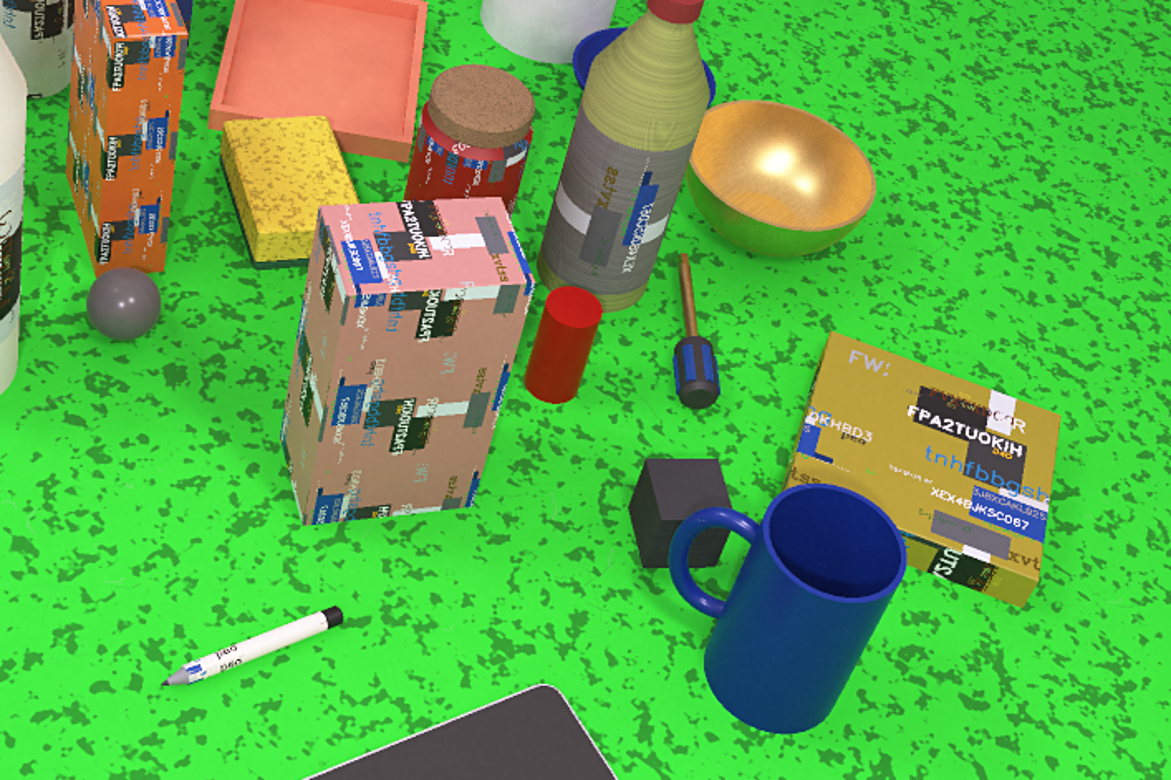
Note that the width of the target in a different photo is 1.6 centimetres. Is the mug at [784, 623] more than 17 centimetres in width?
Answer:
no
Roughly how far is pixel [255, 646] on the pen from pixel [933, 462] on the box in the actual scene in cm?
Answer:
about 39 centimetres
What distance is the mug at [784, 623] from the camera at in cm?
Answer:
about 90 centimetres
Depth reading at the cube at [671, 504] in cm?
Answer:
about 100 centimetres
